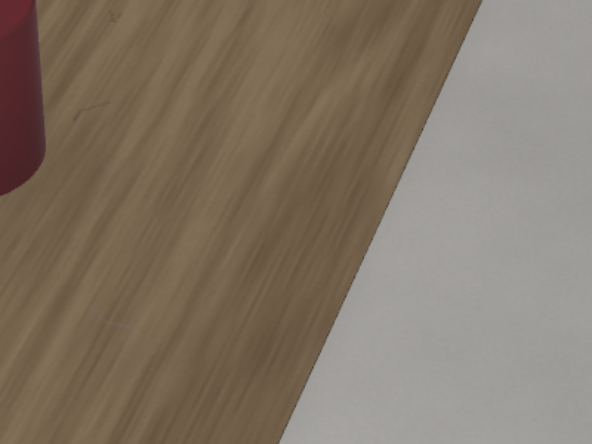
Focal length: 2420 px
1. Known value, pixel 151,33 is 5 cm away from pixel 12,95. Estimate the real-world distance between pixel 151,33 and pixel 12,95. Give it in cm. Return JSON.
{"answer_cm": 5}
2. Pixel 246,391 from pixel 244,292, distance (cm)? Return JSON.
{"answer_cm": 2.1}
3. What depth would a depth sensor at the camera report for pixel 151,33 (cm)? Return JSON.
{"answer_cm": 41.5}
